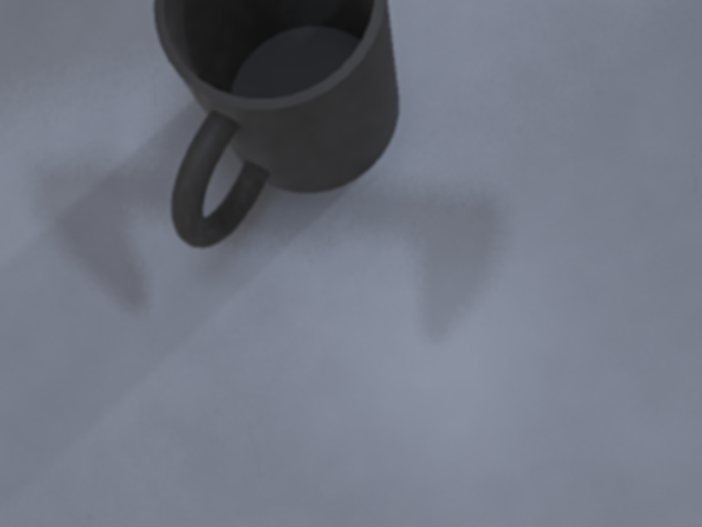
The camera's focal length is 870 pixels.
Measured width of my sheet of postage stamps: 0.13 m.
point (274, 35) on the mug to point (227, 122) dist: 0.09 m
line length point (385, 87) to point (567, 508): 0.152 m
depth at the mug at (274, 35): 0.333 m
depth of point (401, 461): 0.302 m
